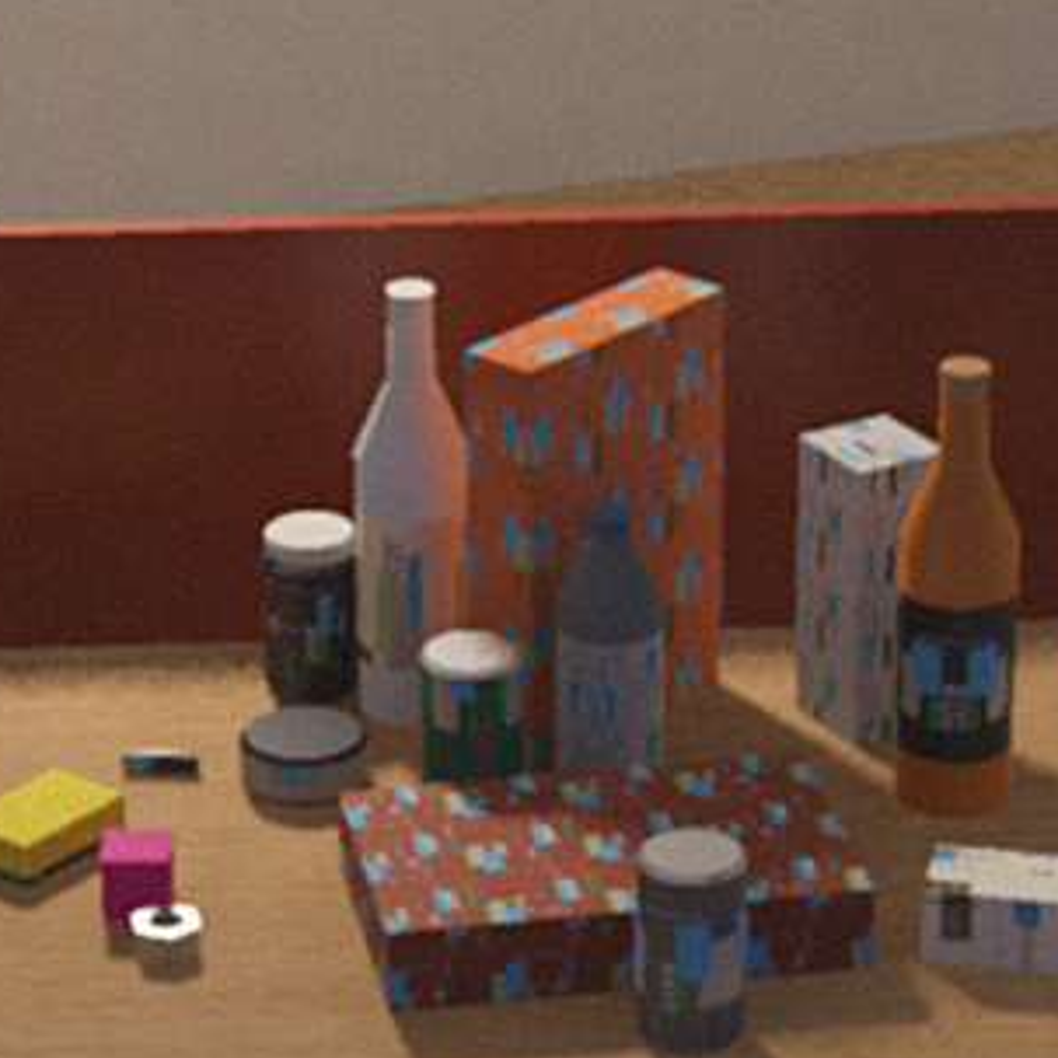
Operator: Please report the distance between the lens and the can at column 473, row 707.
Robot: 3.36 m
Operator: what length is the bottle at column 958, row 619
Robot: 0.31 m
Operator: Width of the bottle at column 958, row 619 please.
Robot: 0.08 m
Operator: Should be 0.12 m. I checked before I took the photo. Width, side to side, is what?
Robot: 0.12 m
